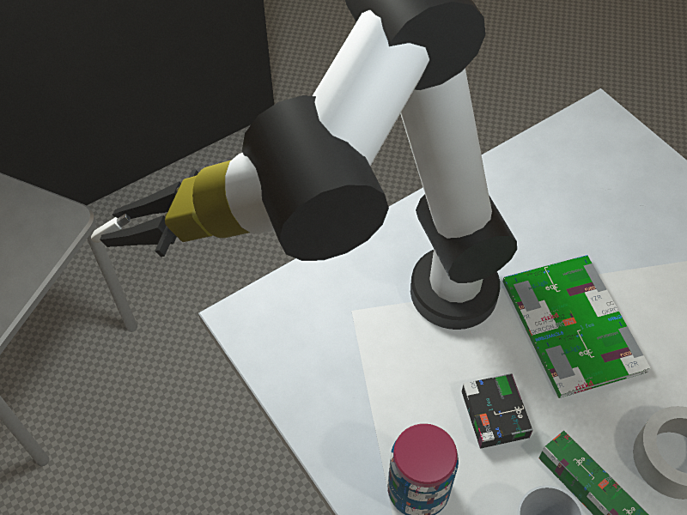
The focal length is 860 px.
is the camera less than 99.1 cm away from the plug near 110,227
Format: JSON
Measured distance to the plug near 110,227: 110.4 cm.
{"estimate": false}

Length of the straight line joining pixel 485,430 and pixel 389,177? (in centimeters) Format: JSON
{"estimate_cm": 167.6}

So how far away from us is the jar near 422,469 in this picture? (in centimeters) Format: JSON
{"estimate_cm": 125.2}

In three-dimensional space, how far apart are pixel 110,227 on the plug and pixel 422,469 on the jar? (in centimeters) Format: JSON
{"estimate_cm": 56.2}

